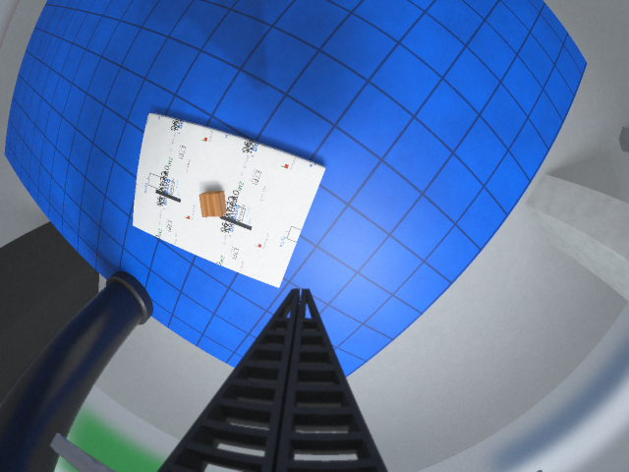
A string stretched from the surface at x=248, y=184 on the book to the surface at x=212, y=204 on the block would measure 3.8 centimeters.
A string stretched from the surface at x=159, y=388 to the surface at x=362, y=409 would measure 203.4 centimeters.
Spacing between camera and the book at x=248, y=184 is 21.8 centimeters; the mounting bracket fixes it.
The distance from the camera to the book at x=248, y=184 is 21.8 centimeters.
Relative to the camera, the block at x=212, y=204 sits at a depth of 21.2 centimeters.
